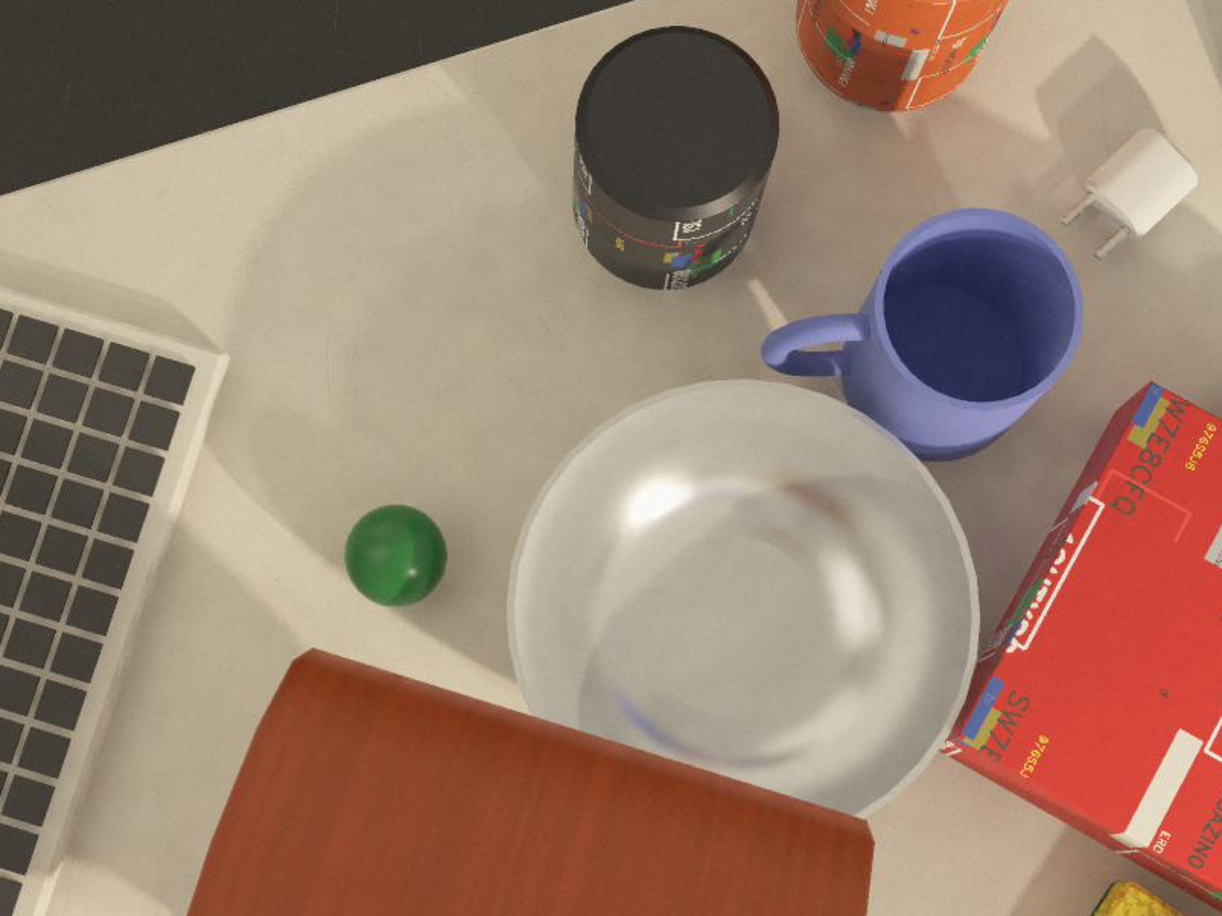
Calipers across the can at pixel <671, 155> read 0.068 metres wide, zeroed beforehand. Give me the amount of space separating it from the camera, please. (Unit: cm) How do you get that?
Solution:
True span = 6.8 cm (given)
Opposite edges: (574, 154), (771, 161)
Span in the image = sqrt((771 - 574)^2 + (161 - 154)^2) = 197 px
Focal length ≈ 2460 px
Distance from the camera = focal length * true span / span in the image = 2460 * 6.8 / 197 = 84.9 cm
